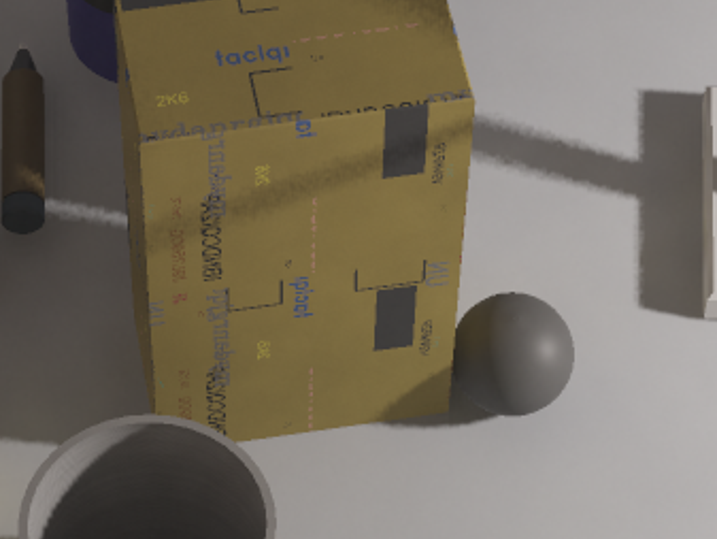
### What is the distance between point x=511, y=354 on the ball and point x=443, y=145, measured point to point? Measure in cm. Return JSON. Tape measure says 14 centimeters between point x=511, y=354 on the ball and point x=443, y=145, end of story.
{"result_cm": 14}

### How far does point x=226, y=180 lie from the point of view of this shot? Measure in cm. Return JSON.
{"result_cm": 105}

